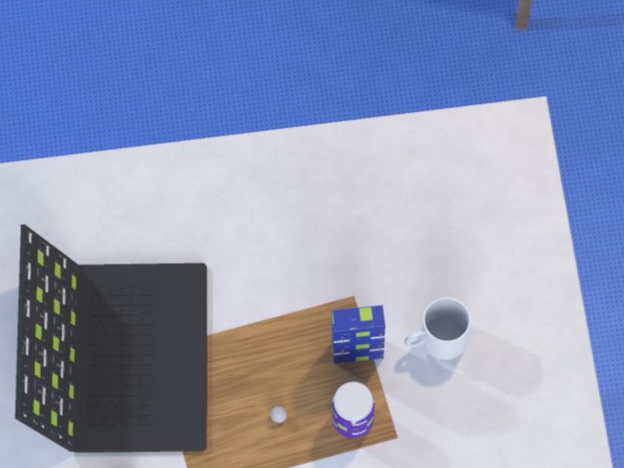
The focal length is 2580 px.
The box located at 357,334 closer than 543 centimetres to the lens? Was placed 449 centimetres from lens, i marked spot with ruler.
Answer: Yes
